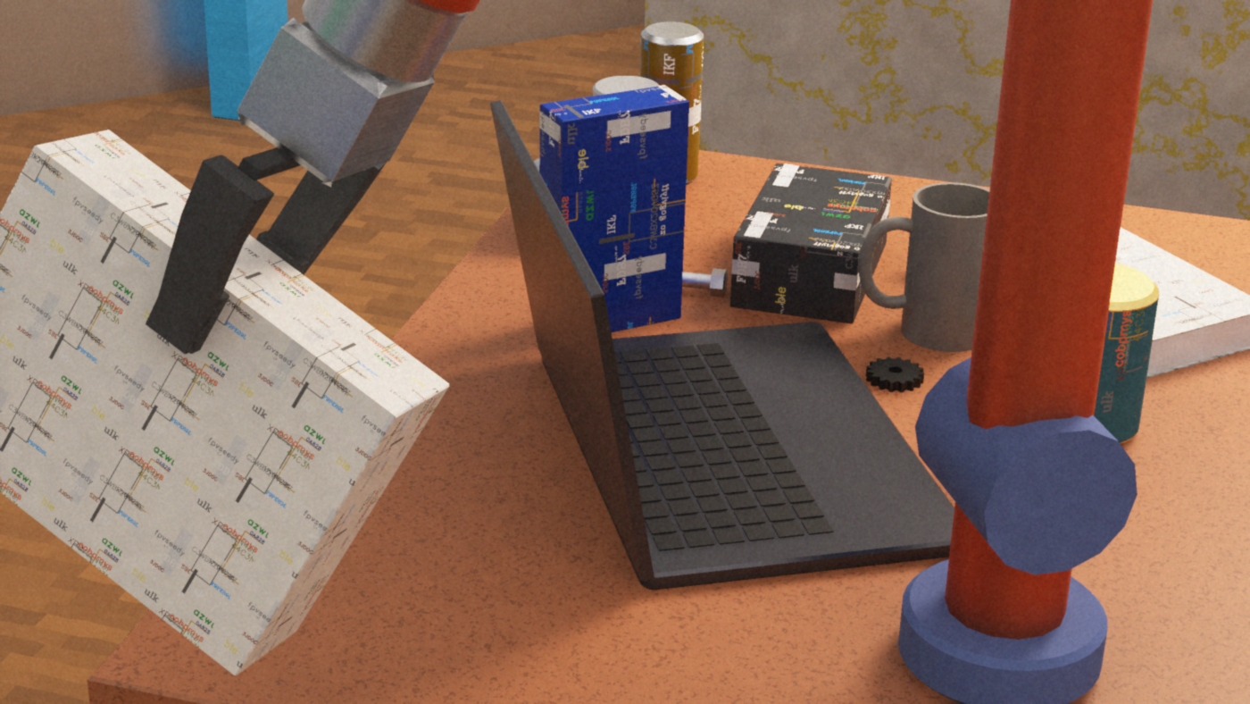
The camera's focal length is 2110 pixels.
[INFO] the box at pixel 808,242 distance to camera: 5 feet
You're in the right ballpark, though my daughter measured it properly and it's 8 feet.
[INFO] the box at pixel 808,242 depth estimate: 8 feet
